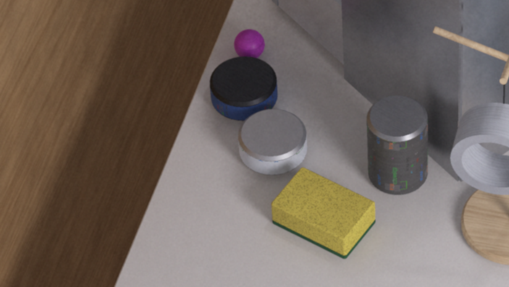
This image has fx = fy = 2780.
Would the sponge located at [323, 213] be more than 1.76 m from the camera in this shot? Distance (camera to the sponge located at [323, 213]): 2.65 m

Yes

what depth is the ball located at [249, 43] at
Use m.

2.8

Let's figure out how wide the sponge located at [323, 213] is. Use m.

0.06

